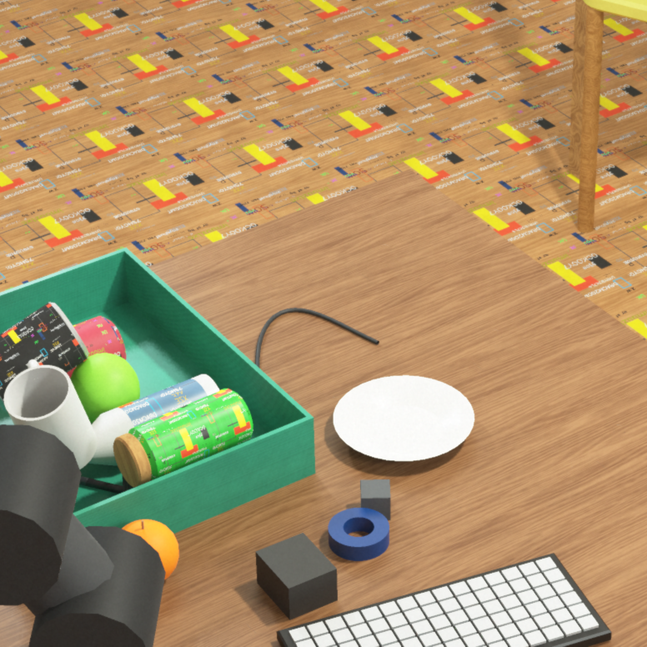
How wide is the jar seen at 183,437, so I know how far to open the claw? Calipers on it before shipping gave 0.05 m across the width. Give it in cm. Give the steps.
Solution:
Actual size = 5.0 cm (given)
Answer: 5.0 cm
